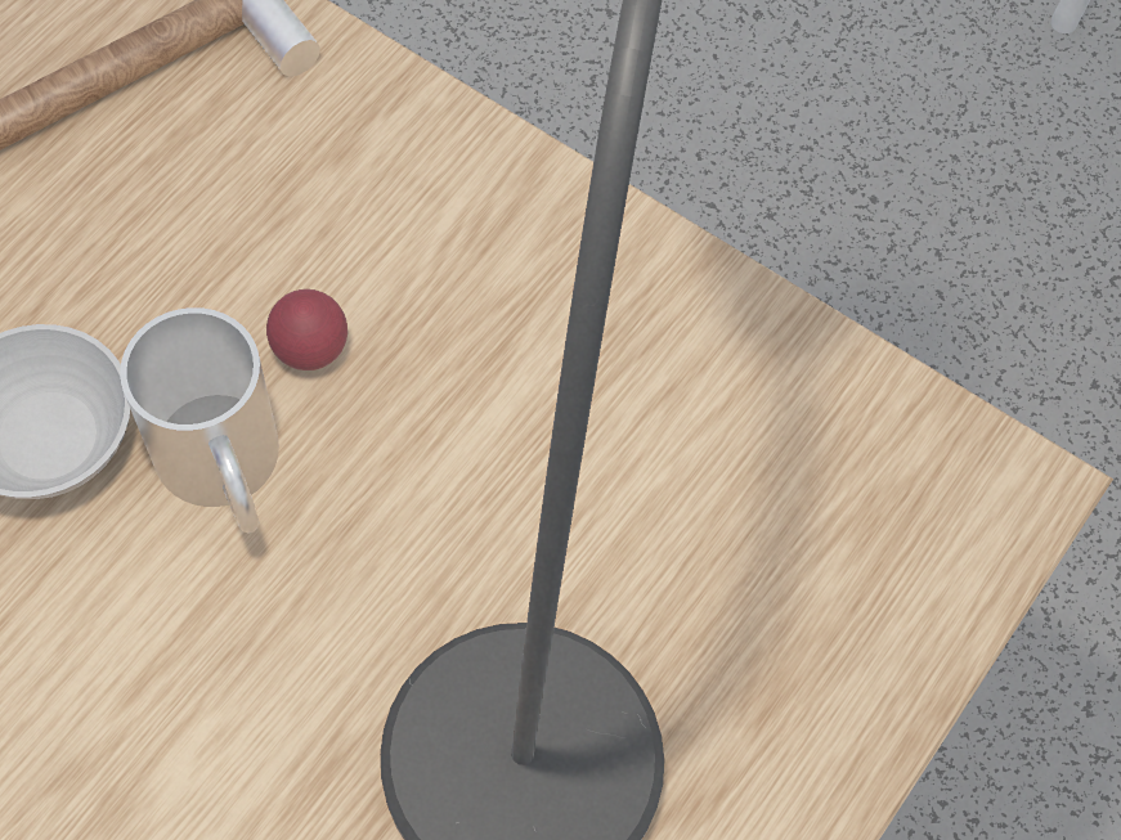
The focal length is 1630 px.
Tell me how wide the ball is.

Around 0.041 m

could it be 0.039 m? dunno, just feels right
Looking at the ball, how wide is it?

Around 0.041 m

